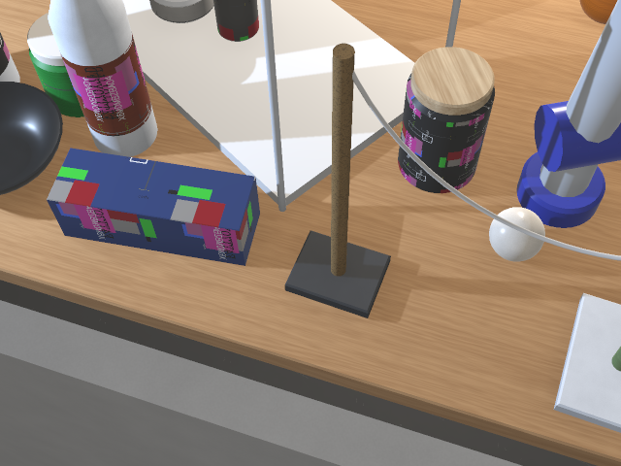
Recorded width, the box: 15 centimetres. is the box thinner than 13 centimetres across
nope

